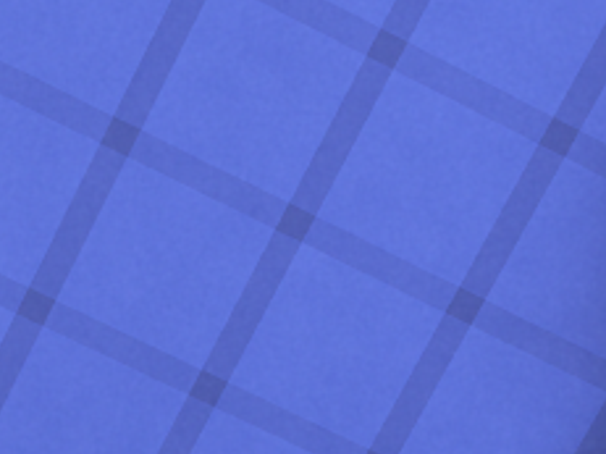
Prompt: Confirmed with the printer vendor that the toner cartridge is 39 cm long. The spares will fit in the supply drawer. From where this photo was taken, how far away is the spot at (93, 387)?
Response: 17.8 cm.

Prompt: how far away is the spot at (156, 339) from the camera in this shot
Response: 17.7 cm.

